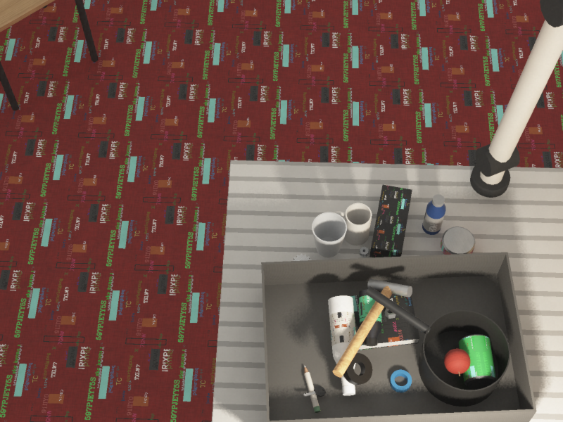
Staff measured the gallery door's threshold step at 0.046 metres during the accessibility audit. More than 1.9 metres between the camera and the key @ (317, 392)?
Yes.

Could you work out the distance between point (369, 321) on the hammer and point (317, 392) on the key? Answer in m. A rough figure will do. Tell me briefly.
That's roughly 0.2 metres.

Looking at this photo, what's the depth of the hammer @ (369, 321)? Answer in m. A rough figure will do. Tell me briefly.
2.3 metres.

